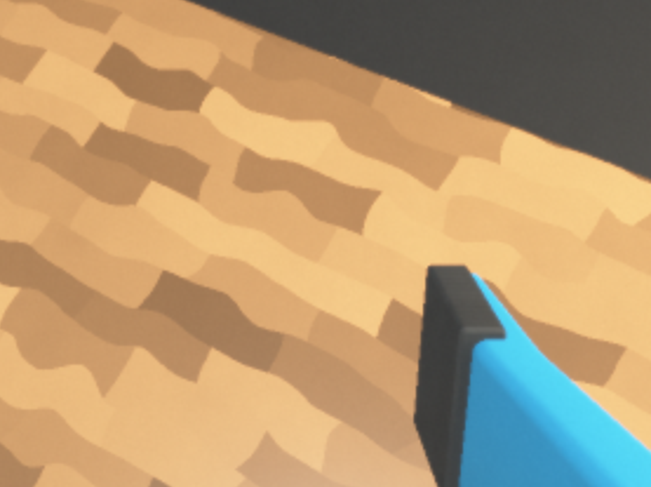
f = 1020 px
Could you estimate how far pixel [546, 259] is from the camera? around 0.411 m
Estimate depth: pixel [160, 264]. around 0.42 m
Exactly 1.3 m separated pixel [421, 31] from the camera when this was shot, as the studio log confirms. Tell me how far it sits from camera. 1.3 m
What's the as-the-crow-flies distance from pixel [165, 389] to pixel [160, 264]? around 0.055 m
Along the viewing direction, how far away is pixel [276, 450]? around 0.41 m
